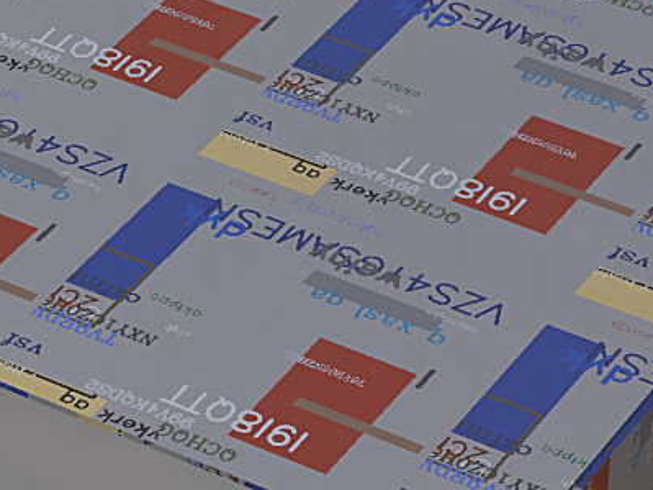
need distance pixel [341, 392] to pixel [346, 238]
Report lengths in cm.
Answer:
3.3
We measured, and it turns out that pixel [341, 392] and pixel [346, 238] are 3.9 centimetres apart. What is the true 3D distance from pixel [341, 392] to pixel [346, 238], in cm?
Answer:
3.9
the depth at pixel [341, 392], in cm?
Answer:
67
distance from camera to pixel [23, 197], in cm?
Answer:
70.7
